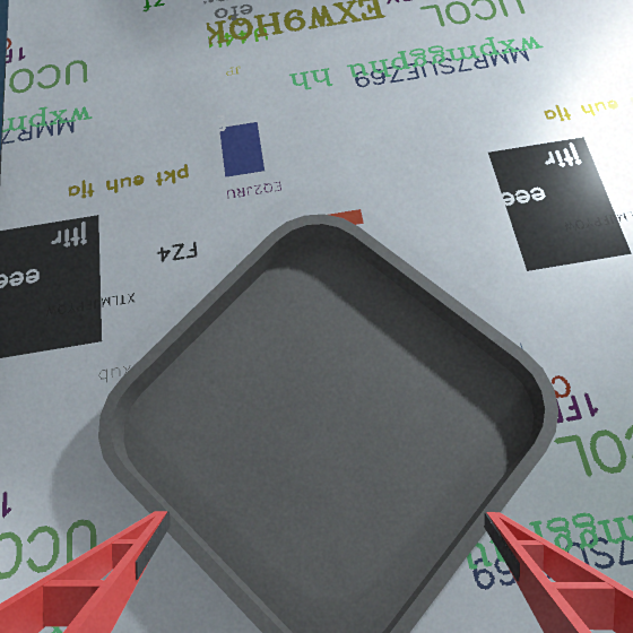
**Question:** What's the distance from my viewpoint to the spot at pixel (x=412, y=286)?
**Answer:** 13.6 inches

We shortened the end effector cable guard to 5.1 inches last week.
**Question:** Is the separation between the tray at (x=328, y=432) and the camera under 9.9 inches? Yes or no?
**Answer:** no

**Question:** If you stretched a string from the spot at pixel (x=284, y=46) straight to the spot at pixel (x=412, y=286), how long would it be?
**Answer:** 8.7 inches

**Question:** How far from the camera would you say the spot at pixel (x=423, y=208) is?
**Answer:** 15 inches

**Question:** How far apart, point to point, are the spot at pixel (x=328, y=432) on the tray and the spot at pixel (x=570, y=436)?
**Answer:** 5.3 inches

